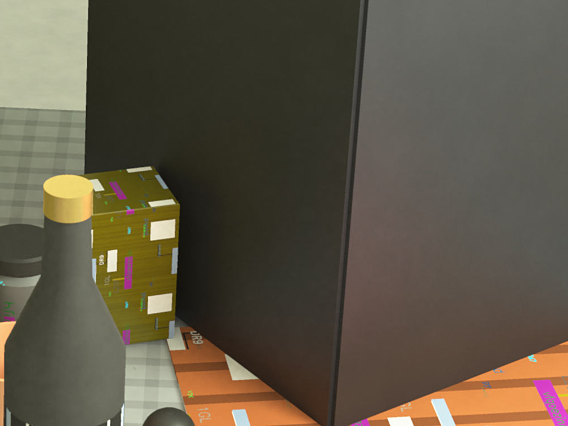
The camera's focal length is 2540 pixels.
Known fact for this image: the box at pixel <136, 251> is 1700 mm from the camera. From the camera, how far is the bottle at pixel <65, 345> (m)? 1.38
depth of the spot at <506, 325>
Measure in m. 1.72
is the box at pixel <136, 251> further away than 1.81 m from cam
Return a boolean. false
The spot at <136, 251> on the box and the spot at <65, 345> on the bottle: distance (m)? 0.32
